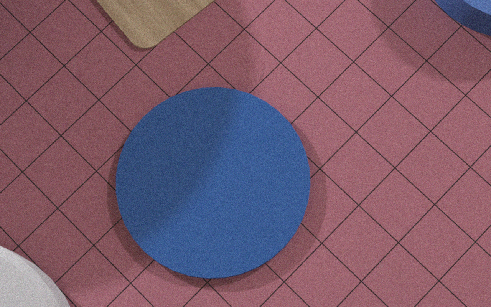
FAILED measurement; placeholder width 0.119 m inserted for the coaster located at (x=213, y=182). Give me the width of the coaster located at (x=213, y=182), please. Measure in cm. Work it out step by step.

Depth: about 44.3 cm
Endpoints: (116, 183), (310, 183)
Size in pixels = 310 - 116 = 194 px
Focal length: about 900 px
Physical size = depth * size in pixels / focal length = 44.3 * 194 / 900 = 9.5 cm
